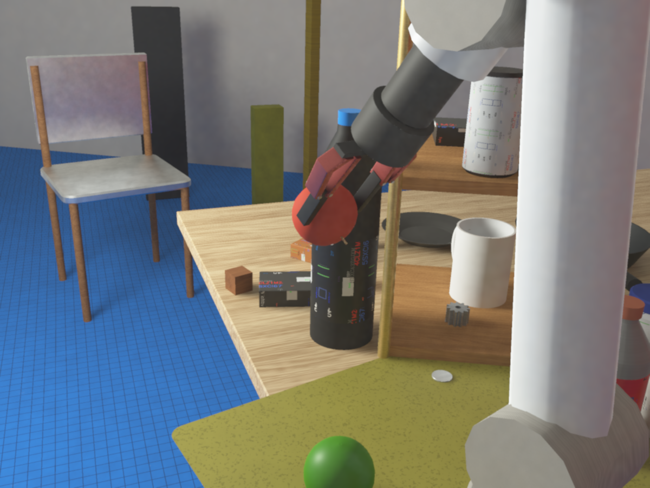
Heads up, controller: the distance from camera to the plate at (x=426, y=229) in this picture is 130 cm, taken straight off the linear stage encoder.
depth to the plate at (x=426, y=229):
130 cm.
